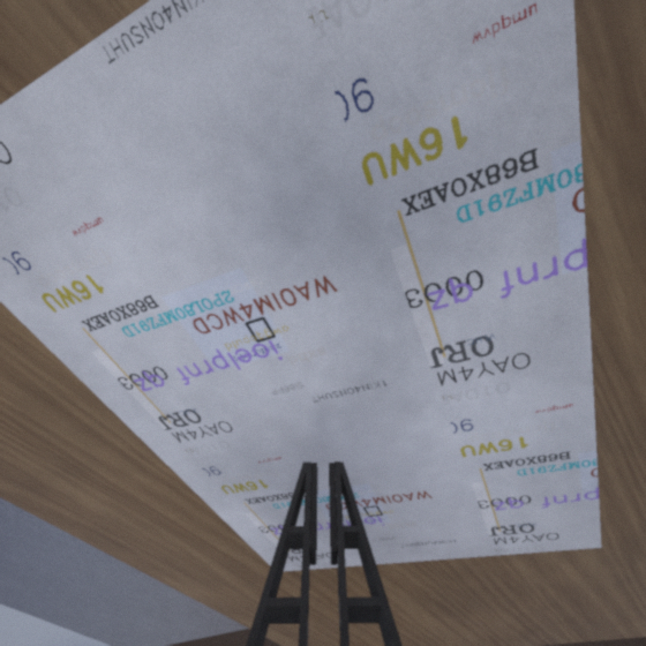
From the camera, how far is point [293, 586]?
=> 28.5 centimetres.
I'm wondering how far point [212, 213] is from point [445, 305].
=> 8.5 centimetres.
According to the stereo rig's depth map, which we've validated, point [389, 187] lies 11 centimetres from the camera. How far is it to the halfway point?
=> 5.5 centimetres.
